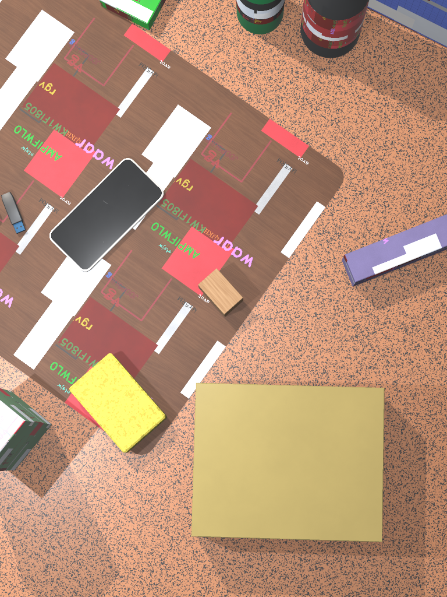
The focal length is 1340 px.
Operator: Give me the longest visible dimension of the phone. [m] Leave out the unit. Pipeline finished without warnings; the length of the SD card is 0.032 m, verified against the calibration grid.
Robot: 0.14
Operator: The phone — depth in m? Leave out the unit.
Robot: 1.67
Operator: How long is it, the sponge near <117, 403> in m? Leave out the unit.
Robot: 0.1
